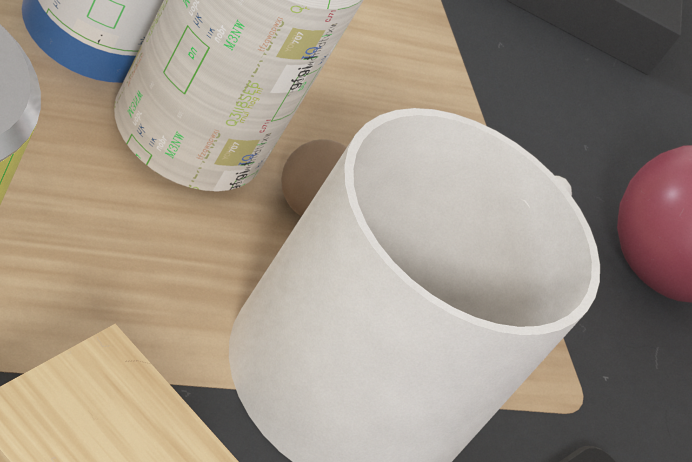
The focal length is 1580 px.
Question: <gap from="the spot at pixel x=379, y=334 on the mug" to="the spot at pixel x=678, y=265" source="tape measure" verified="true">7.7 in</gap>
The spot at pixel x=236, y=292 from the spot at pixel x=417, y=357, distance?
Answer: 4.1 in.

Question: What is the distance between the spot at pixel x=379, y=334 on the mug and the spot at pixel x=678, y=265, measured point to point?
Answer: 7.7 in.

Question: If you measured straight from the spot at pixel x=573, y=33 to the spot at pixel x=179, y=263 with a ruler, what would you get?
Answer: 11.4 in.

